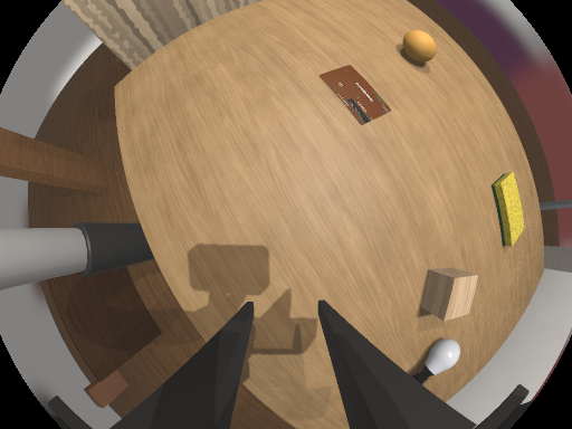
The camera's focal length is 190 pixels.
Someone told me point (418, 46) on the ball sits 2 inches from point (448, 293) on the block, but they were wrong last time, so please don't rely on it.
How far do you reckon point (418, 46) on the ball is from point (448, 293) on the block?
12.9 inches.
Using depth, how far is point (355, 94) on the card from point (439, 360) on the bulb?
14.1 inches.
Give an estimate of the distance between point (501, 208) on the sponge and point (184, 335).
64.2 inches.
